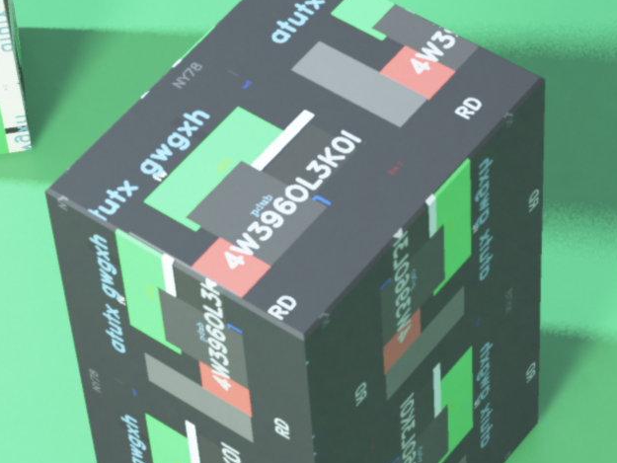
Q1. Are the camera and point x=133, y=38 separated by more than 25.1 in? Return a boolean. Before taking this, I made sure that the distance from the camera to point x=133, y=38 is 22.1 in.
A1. false

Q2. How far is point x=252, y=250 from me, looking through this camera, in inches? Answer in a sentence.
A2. The depth is 16.1 in.

